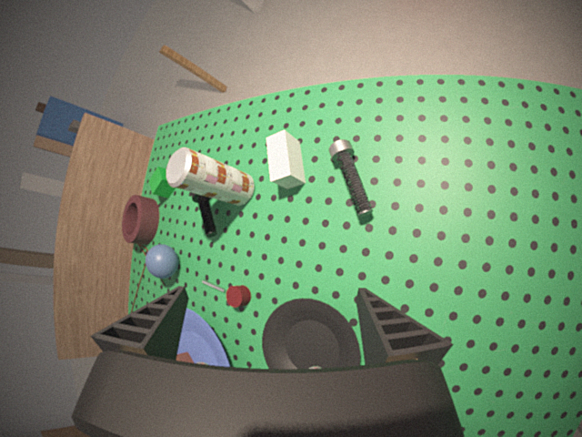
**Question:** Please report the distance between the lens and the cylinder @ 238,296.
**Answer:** 364mm

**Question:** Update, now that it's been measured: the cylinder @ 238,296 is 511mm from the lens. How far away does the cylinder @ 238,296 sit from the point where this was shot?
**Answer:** 511mm

